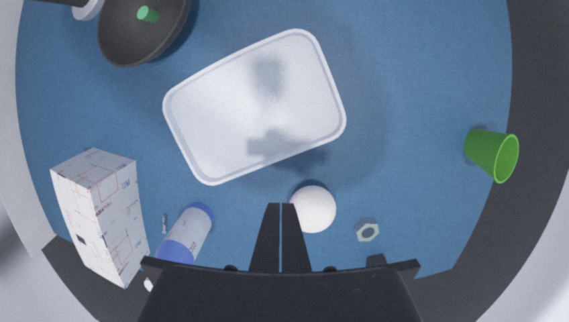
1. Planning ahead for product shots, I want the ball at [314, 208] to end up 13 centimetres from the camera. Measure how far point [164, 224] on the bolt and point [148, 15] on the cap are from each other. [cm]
29.8 centimetres
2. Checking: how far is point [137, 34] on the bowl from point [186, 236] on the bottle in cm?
26.5 centimetres
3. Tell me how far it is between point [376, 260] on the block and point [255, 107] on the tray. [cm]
29.7 centimetres
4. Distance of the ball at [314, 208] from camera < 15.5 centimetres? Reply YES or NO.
NO
